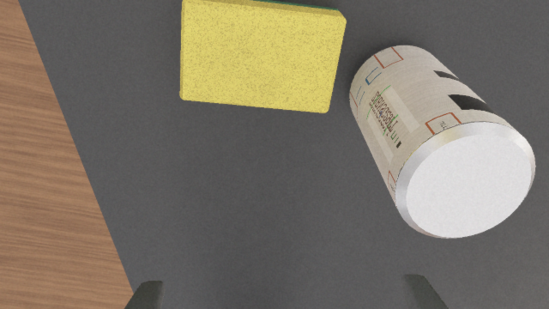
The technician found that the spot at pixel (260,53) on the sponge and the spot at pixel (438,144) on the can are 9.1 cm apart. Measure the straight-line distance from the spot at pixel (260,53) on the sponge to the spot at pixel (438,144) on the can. 9.1 cm
